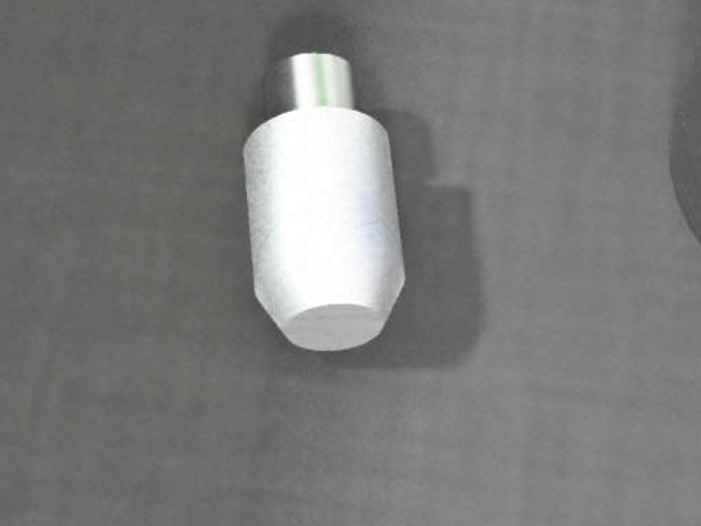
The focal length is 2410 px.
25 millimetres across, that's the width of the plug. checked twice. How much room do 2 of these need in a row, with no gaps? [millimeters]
That comes to 50 millimetres.
